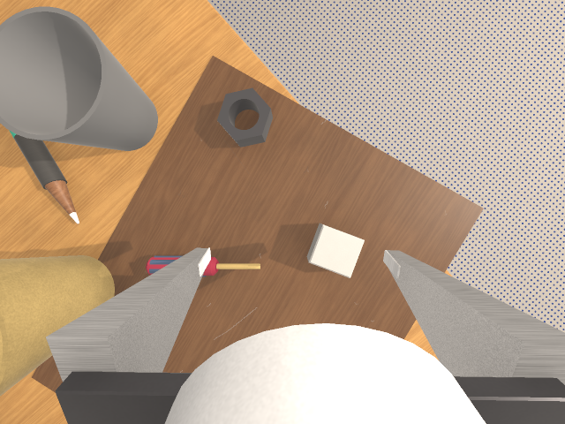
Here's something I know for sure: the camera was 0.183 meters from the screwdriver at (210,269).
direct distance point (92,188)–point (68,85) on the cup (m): 0.078
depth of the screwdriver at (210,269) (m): 0.183
